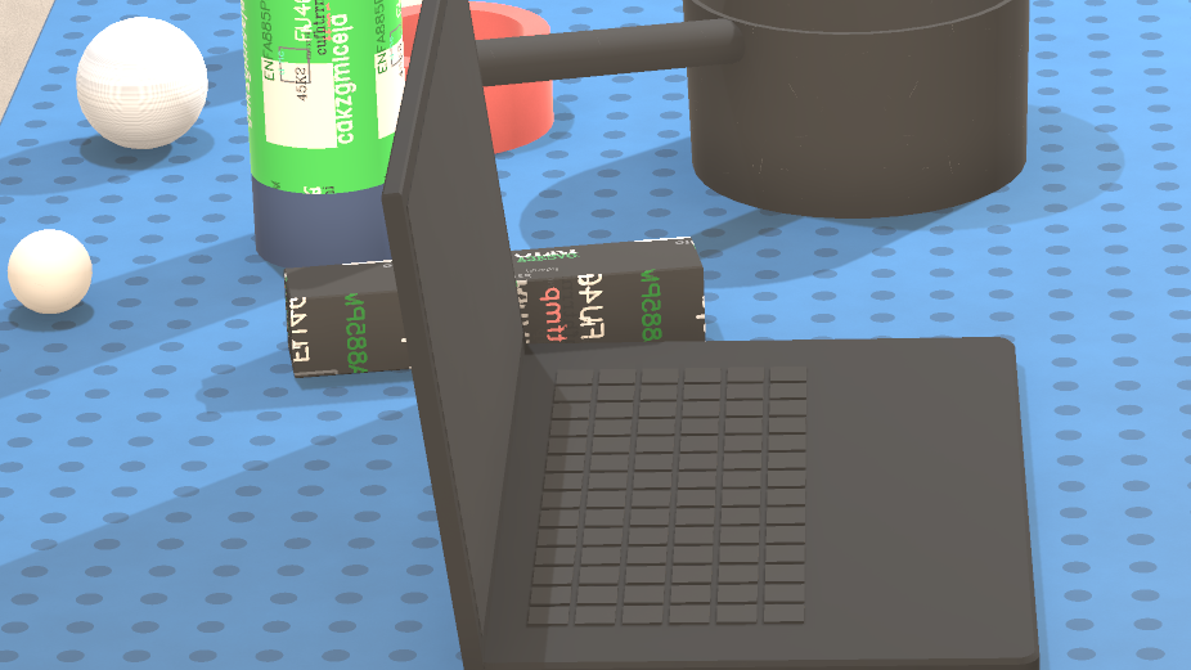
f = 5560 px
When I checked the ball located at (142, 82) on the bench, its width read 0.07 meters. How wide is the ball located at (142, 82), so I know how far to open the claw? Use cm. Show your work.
Actual span = 7.0 cm, as given
Answer: 7.0 cm
